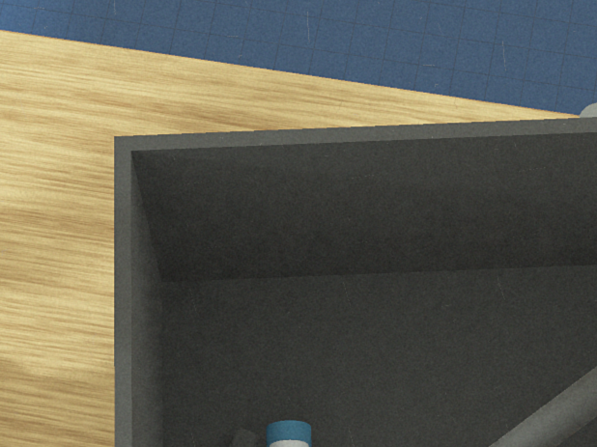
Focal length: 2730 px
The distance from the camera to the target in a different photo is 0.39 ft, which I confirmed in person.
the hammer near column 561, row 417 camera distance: 6 ft.
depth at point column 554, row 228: 6 ft.
